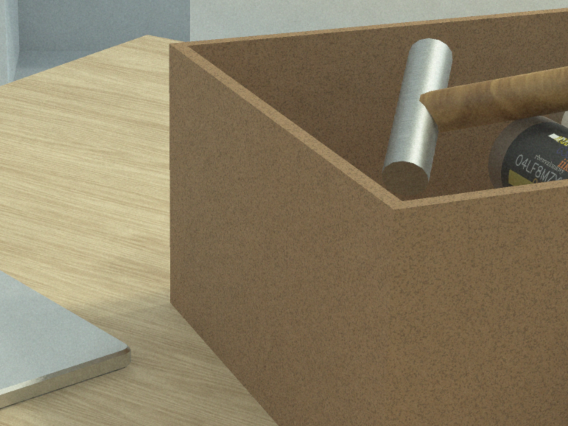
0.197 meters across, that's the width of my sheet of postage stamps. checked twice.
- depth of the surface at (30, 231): 1.168 meters.
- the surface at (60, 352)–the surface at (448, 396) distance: 0.268 meters.
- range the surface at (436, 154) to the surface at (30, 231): 0.294 meters.
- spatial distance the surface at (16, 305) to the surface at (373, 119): 0.254 meters.
